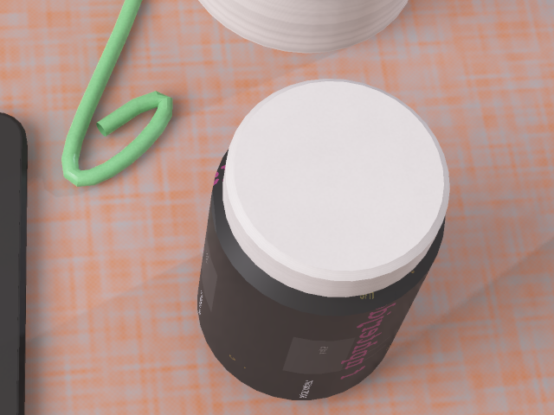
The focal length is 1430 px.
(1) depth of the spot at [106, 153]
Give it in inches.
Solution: 18.9 in.
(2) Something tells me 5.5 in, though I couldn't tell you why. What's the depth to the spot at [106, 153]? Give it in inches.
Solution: 18.9 in.
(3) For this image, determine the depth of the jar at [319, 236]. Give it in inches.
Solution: 14.3 in.
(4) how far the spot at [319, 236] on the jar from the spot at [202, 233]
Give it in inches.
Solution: 4.4 in.
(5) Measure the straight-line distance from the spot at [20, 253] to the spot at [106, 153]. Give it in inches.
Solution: 1.9 in.
